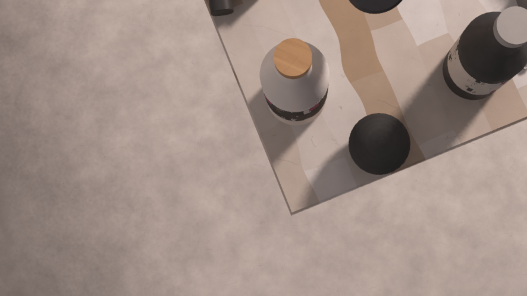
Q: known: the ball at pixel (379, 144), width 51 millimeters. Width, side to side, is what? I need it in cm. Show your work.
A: Actual span = 5.1 cm, as given
So the width is 5.1 cm.
